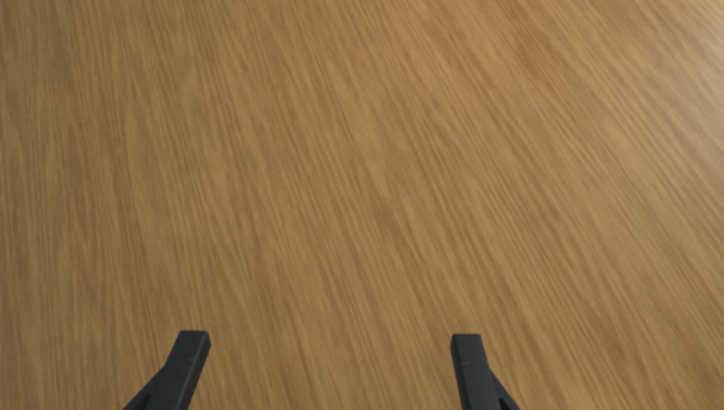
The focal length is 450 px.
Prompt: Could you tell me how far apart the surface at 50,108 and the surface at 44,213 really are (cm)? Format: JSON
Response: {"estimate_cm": 9}

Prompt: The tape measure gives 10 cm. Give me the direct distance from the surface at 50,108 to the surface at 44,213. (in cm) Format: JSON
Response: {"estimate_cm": 10}

